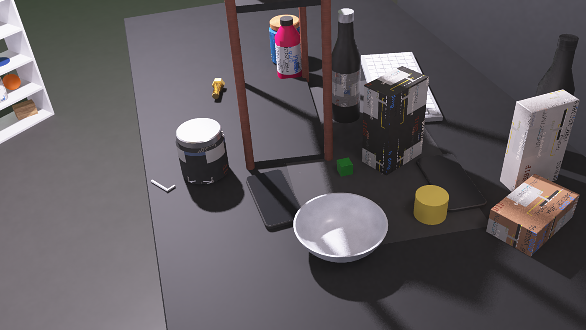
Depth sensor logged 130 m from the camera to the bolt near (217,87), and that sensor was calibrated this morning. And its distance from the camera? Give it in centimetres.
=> It looks closer to 129.7cm, so I'd double-check that 130 m.
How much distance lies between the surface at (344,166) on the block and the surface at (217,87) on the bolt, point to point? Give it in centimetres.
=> 41.9cm
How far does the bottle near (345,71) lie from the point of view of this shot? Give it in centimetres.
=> 111cm
